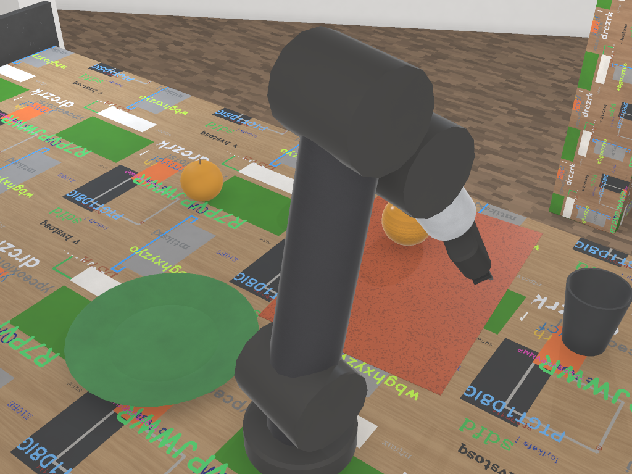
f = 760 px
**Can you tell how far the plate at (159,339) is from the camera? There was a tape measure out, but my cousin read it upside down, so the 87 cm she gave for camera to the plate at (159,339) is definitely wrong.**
Roughly 99.9 cm.

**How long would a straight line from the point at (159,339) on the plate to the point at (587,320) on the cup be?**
Roughly 55 cm.

